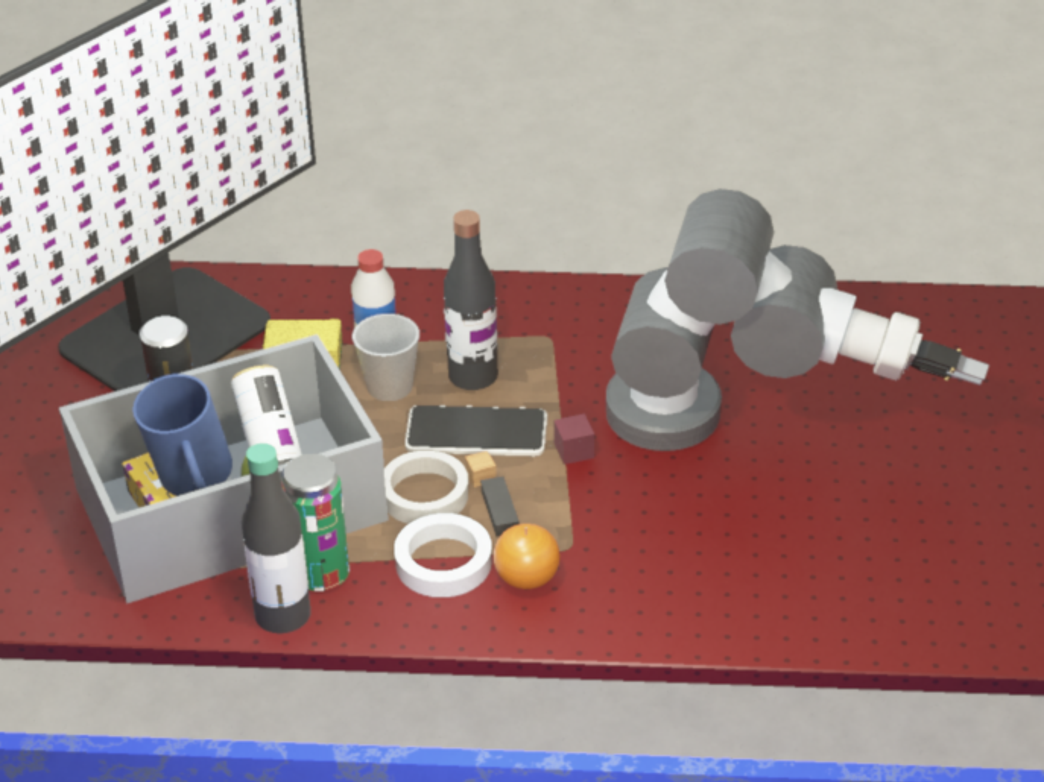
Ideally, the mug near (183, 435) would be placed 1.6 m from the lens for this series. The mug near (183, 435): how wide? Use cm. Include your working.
Distance from the camera ≈ 234.9 cm
Opposite edges: (146, 445), (217, 421)
Size in pixels = √((217 - 146)² + (445 - 421)²) = 75 px
Focal length ≈ 2210 px
True size = distance from the camera · size in pixels / focal length = 234.9 · 75 / 2210 = 8.0 cm
